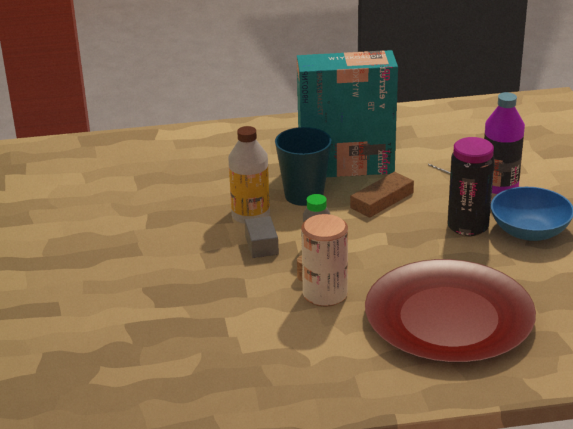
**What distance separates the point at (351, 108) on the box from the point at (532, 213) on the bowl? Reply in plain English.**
My estimate is 0.34 m.

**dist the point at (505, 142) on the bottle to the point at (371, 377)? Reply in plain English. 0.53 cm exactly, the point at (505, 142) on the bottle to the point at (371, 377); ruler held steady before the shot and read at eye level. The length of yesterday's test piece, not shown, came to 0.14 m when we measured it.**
That 0.53 cm doesn't fit this picture. I'd estimate 0.53 m.

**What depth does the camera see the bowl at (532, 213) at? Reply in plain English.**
It's about 1.88 m away.

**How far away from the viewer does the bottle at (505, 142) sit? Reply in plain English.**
The camera is 1.89 m from the bottle at (505, 142).

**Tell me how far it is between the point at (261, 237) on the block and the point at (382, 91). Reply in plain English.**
0.33 m

